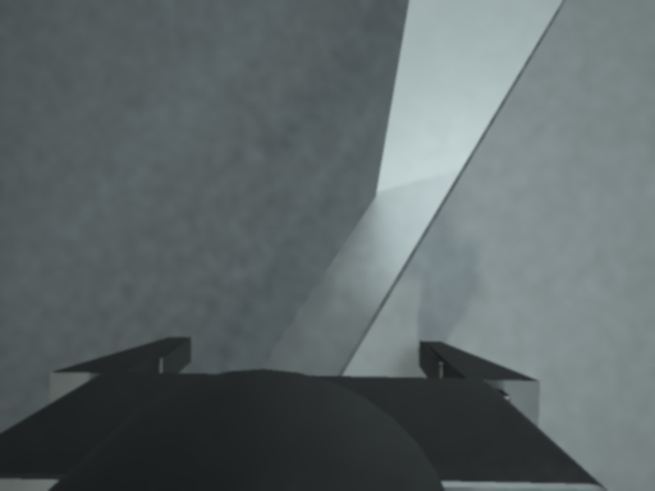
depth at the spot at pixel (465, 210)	19 cm
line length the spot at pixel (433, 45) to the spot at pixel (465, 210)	142 cm
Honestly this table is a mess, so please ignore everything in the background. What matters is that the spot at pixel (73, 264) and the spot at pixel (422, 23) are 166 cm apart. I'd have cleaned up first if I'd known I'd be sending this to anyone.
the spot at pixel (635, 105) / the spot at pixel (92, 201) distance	38 cm
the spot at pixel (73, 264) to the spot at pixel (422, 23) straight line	166 cm
